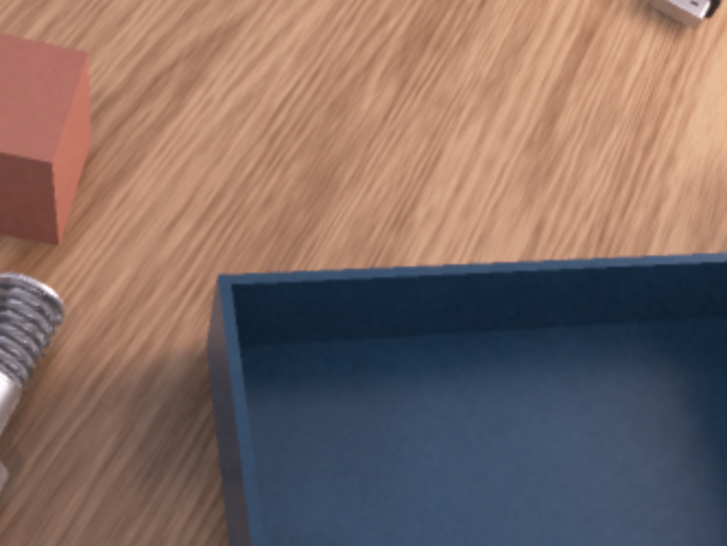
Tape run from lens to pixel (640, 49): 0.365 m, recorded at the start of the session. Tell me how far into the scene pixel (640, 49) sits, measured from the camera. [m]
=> 0.365 m
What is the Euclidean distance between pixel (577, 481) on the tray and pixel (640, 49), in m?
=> approx. 0.173 m
